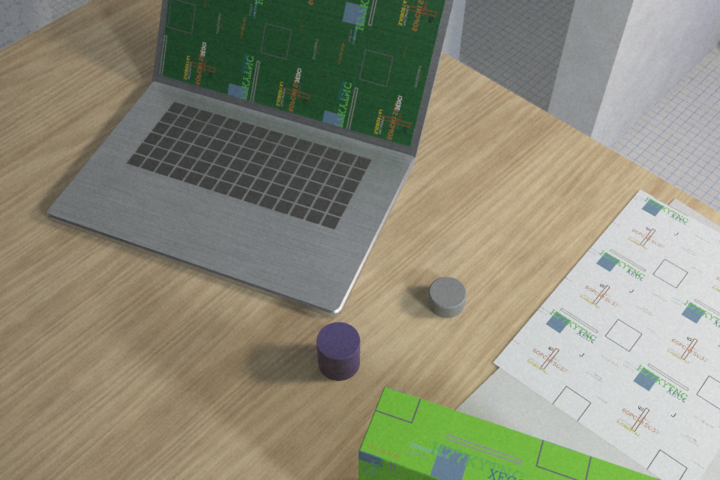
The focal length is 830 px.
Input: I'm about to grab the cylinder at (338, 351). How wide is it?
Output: The cylinder at (338, 351): about 0.039 meters.
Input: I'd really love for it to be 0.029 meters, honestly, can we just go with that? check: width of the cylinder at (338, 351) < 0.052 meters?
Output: Yep.
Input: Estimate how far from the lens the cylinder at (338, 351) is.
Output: 0.776 meters.
